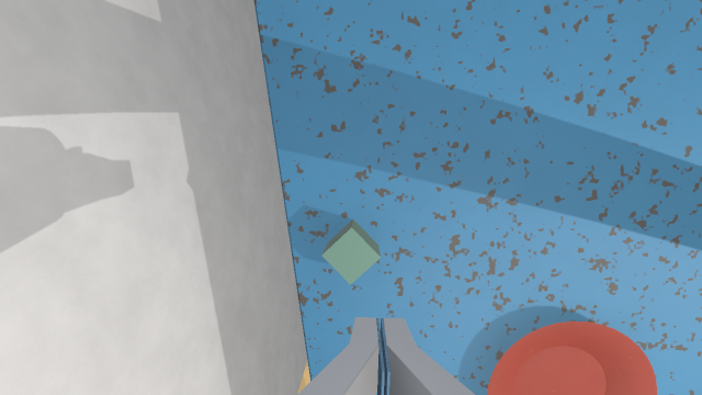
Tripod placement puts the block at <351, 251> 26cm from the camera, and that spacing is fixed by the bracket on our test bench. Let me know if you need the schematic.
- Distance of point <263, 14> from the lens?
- 27.4cm
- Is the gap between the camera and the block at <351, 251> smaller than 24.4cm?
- no
